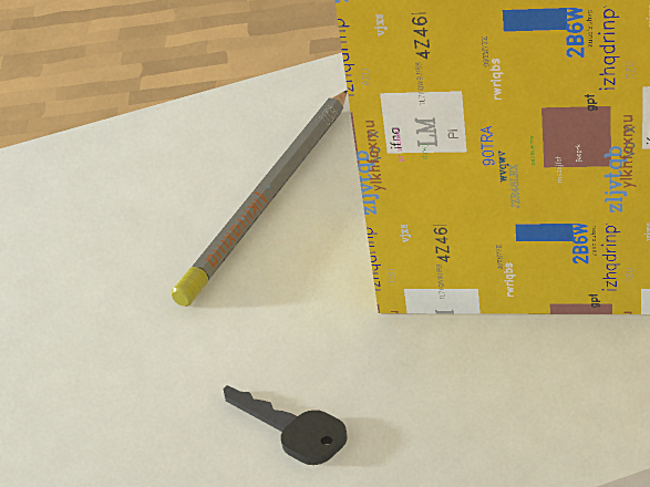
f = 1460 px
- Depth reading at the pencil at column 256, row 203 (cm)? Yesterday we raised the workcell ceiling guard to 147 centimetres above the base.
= 58.1
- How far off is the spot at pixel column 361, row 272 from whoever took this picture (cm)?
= 55.1
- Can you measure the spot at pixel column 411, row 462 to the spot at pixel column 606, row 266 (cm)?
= 9.7
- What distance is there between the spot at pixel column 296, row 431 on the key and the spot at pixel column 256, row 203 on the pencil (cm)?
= 12.5
